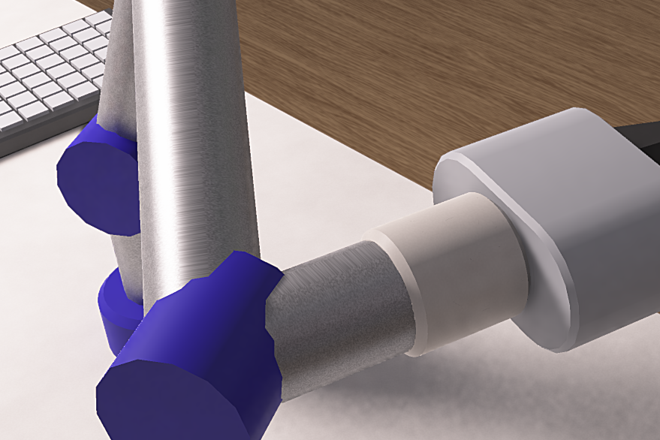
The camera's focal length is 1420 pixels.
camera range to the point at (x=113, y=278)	76.8 cm
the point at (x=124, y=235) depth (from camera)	70.6 cm
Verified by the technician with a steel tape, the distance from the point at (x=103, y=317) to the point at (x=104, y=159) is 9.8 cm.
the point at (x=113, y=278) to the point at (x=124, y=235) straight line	6.3 cm
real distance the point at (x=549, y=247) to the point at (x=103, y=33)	58.9 cm
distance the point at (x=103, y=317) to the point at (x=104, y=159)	9.8 cm
